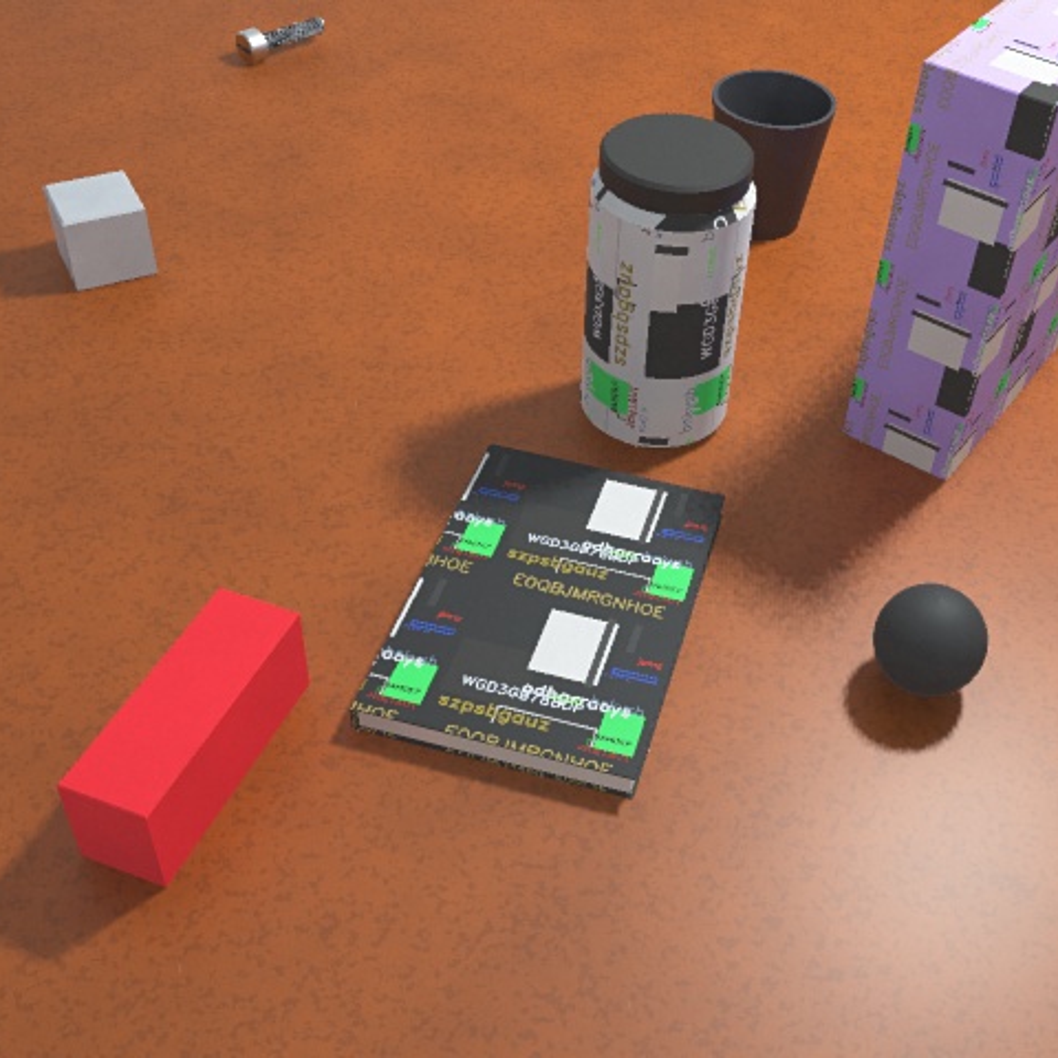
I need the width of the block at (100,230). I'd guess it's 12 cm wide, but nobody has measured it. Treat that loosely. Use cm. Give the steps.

Distance from the camera ≈ 76.8 cm
Edge pixels: (55, 240), (145, 220)
Apparent size = √((145 − 55)² + (240 − 220)²) = 92 px
Focal length ≈ 1410 px
Real size = distance from the camera × apparent size / focal length = 76.8 × 92 / 1410 = 5.0 cm
